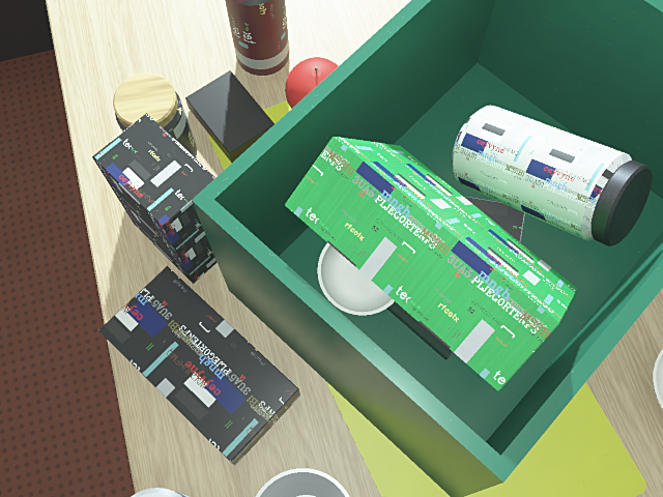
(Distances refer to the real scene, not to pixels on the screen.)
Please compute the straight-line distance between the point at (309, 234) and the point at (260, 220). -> 0.127 m
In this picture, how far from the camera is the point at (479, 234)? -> 0.563 m
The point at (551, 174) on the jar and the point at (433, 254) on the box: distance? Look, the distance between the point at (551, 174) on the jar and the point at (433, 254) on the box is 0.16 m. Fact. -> 0.16 m
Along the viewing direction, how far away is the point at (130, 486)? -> 1.633 m
